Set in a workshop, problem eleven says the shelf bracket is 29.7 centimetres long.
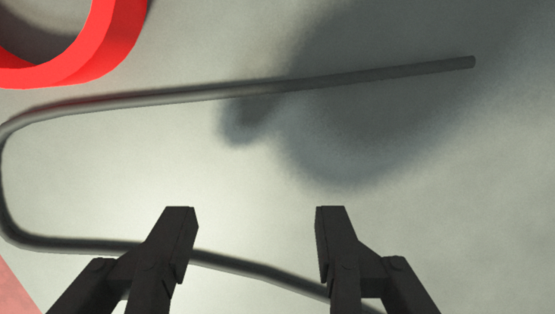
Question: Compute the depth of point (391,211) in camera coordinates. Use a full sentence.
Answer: Point (391,211) has a depth from the camera of 15.4 centimetres.

